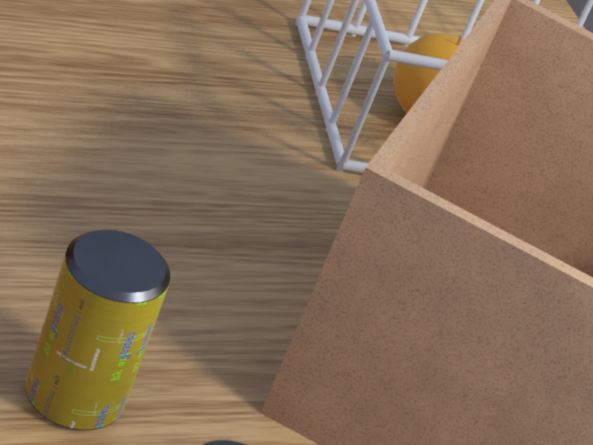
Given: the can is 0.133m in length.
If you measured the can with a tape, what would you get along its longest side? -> The overall length of the can works out to 0.133m.
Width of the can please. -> The width of the can is 0.064m.
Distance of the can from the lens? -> The camera depth at the can is 1.131m.
